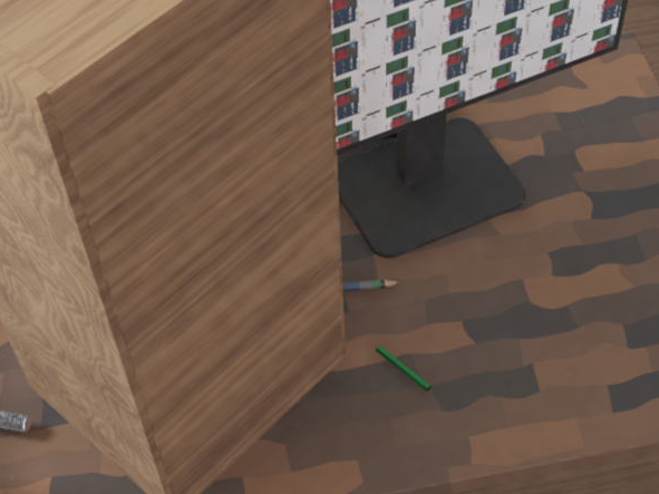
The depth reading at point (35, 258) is 103.7 cm.
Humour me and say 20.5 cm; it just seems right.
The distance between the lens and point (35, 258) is 103.7 cm.
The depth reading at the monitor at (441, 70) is 140.2 cm.
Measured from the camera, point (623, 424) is 135.3 cm away.
